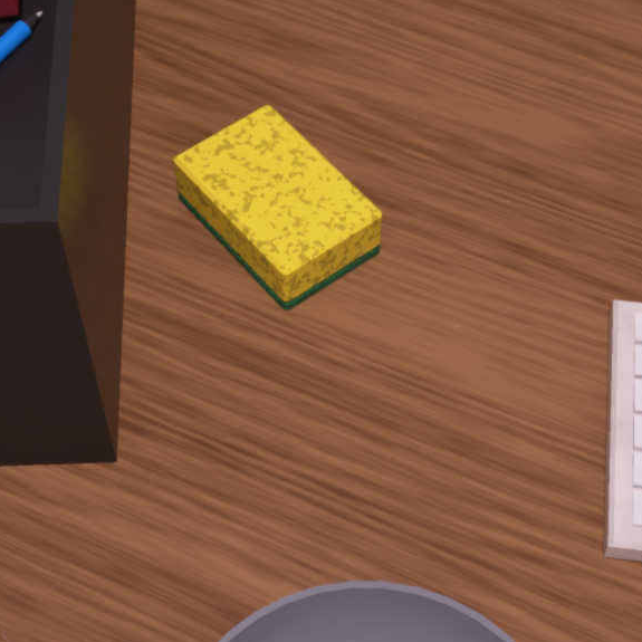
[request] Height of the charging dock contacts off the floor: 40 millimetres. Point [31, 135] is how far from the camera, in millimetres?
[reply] 731 millimetres
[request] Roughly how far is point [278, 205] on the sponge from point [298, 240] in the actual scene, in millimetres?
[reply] 23 millimetres
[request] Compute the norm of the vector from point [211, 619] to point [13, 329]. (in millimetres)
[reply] 149 millimetres
